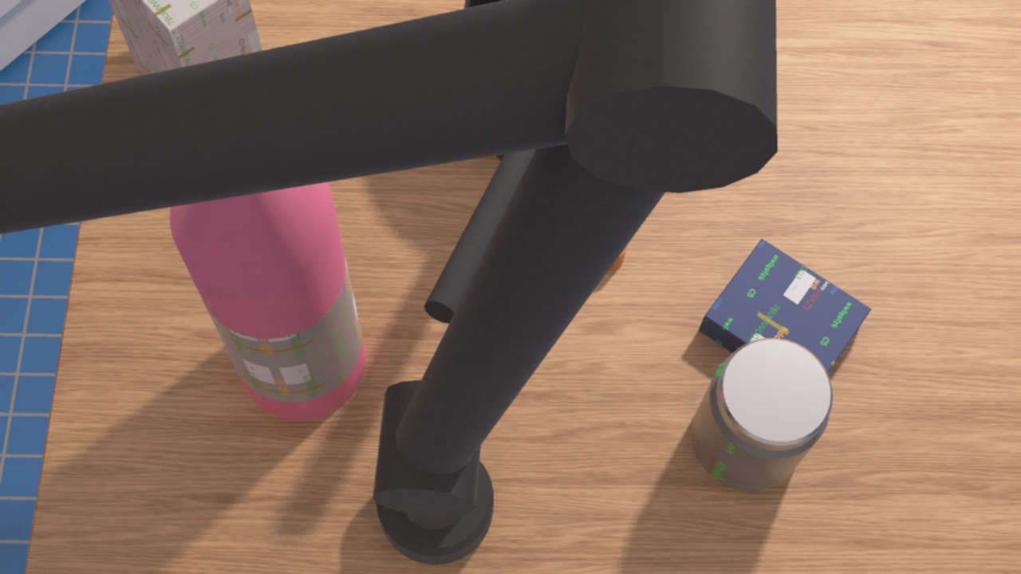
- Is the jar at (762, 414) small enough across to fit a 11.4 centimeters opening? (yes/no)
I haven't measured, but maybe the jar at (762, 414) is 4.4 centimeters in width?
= Yes
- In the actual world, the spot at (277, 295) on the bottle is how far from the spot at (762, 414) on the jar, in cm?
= 30.5
